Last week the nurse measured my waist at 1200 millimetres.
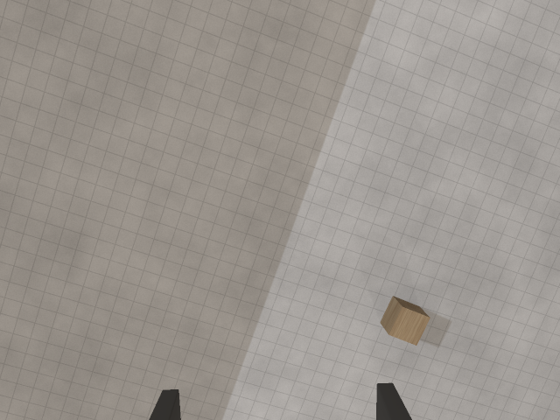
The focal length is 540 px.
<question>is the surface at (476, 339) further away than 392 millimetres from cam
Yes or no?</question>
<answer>Yes.</answer>
